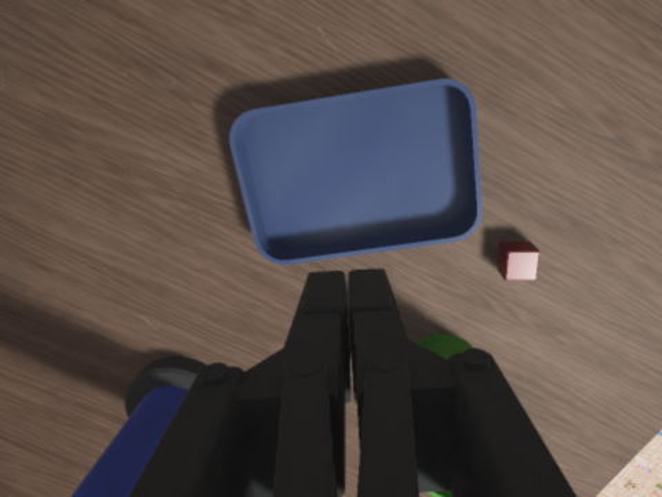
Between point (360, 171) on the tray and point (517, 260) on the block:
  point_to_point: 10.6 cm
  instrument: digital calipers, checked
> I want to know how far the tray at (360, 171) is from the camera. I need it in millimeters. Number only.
257
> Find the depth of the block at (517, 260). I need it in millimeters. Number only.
249
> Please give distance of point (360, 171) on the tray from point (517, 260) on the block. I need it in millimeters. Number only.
106
